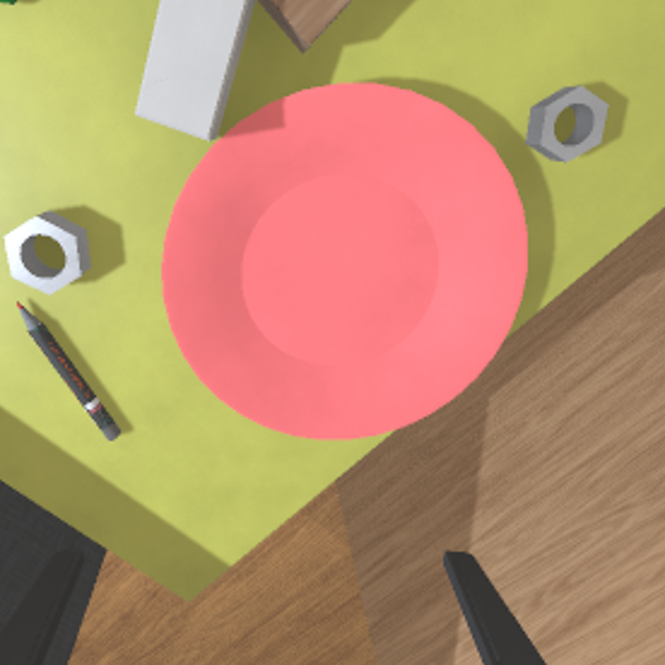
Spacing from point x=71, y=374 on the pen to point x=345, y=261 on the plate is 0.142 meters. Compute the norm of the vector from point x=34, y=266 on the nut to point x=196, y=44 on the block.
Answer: 0.119 meters
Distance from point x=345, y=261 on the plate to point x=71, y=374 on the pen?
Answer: 0.142 meters
